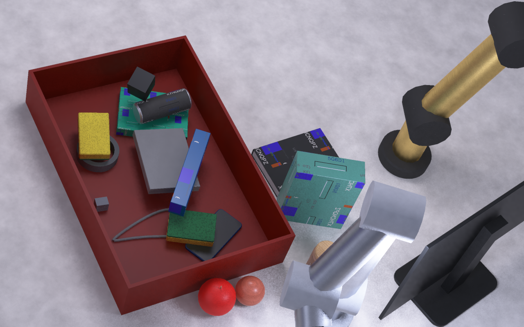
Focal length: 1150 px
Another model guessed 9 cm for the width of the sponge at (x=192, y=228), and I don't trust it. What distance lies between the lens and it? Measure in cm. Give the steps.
True size ≈ 7.4 cm
Endpoints: (189, 243), (193, 211)
Size in the image = √((193 - 189)² + (243 - 211)²) = 32 px
Depth = focal length · true size / size in the image = 1150 · 7.4 / 32 = 265.9 cm
